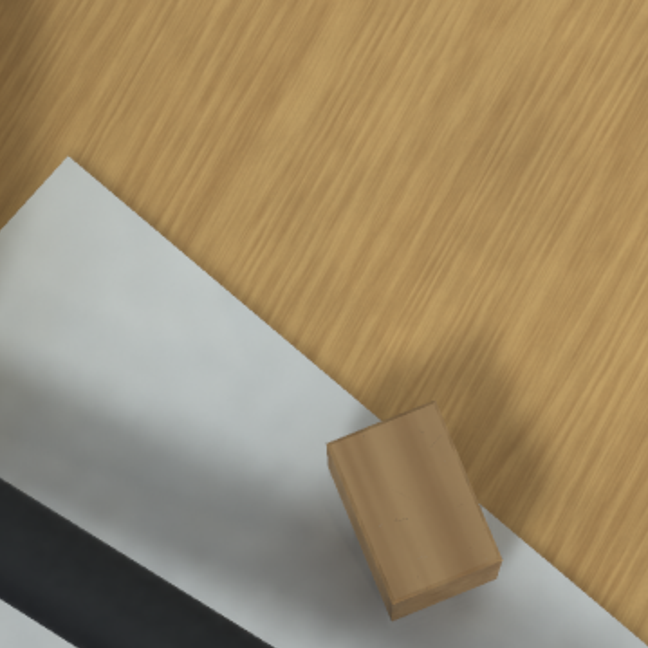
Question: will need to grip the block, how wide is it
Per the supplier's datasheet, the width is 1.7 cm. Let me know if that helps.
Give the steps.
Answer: True size ≈ 1.7 cm (from the question)
There's nothing to calculate: the width is 1.7 cm.
